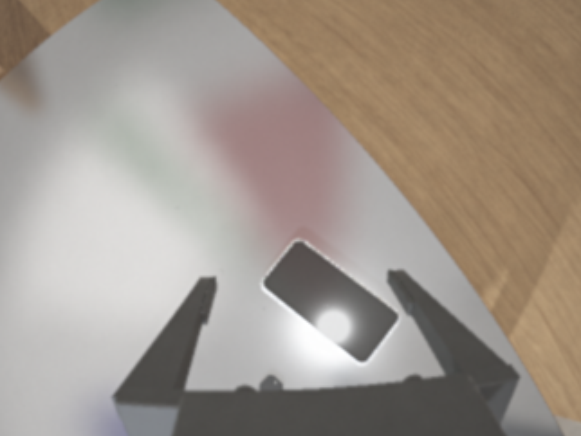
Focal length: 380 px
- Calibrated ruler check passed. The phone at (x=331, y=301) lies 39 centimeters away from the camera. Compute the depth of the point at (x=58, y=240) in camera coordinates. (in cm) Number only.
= 46.5
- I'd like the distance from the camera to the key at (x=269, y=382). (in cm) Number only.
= 37.4
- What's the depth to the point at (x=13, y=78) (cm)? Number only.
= 61
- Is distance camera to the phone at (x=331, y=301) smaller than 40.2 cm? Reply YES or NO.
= YES.
